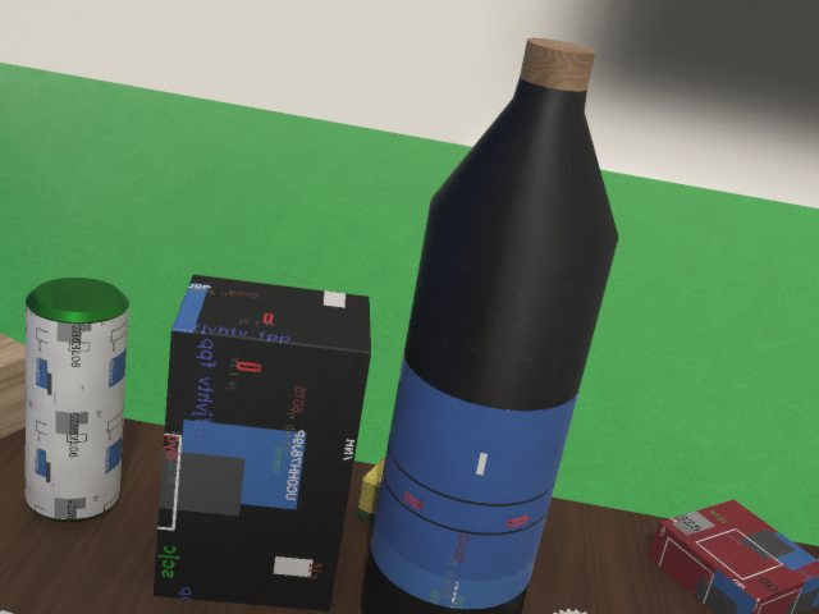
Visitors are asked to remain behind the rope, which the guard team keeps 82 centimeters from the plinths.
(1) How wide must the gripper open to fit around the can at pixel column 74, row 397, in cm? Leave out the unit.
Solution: 5.1
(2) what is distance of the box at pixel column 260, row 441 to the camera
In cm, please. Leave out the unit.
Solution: 48.6
